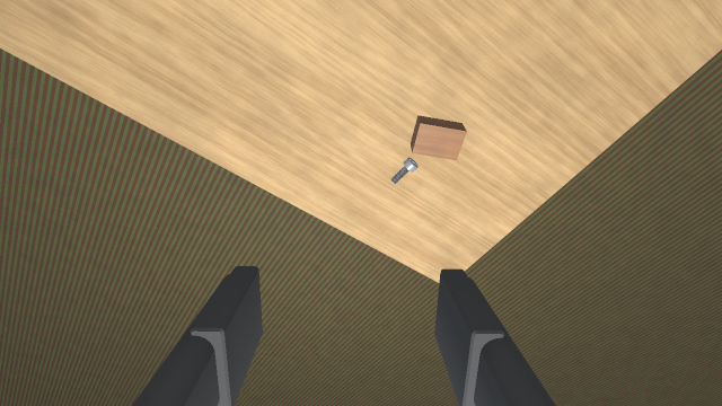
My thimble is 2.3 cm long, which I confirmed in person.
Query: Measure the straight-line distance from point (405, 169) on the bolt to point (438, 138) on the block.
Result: about 5.2 cm
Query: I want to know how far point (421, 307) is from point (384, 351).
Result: about 42.1 cm
